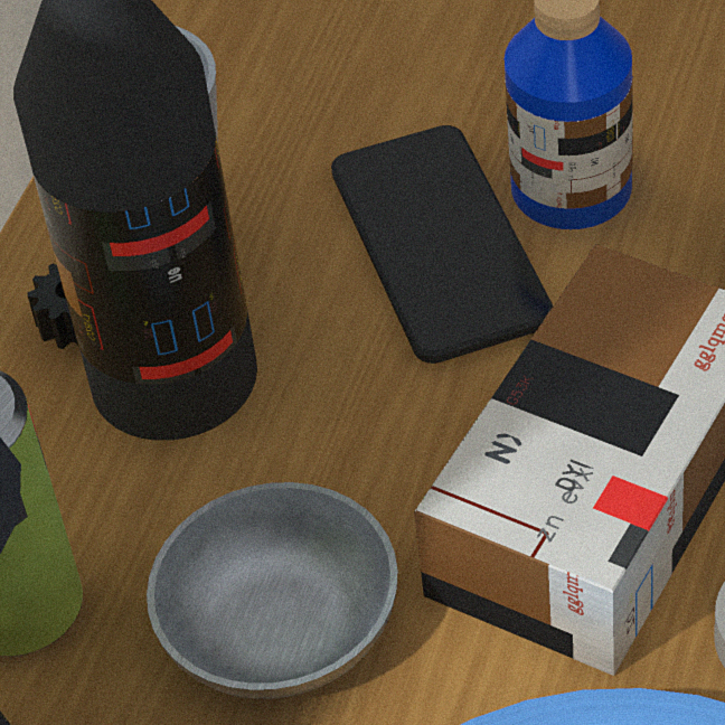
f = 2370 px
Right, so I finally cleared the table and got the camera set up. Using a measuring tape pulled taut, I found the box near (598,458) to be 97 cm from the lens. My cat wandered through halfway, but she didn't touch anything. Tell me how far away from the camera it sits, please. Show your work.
Distance = 97.0 cm (from the question)
There's nothing to calculate: the depth is 97.0 cm.
